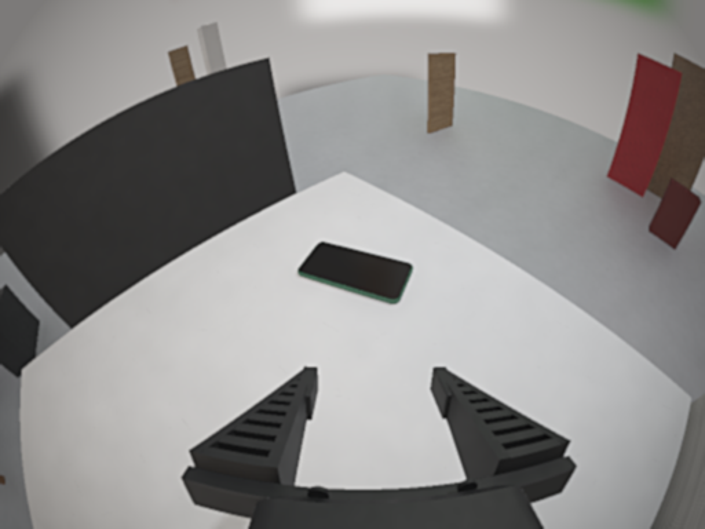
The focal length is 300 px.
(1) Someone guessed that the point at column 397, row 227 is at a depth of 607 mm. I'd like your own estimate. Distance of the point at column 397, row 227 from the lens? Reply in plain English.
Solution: About 445 mm from the camera.
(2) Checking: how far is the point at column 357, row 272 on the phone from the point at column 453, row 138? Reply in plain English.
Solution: I get 2542 mm.
